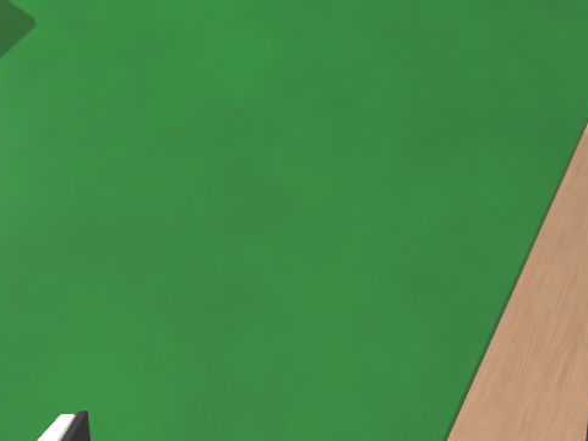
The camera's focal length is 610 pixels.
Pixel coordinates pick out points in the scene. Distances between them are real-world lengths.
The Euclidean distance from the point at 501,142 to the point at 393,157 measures 5.3 cm.
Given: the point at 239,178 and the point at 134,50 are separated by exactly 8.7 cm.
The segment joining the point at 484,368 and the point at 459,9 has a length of 97.9 cm.
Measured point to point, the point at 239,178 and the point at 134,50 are 8.7 cm apart.
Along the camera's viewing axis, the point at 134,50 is 28.7 cm out.
